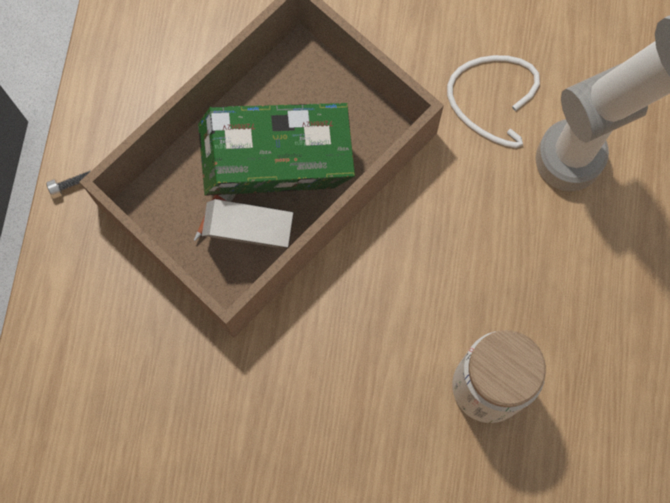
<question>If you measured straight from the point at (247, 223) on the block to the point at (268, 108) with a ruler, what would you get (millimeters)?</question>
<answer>111 mm</answer>
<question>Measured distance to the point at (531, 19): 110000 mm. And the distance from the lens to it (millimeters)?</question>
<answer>110000 mm can't be right. It looks like about 1112 mm.</answer>
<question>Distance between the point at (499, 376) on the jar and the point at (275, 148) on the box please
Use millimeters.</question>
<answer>297 mm</answer>
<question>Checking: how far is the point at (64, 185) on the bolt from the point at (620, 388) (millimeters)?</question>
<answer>594 mm</answer>
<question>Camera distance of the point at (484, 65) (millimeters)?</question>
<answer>1099 mm</answer>
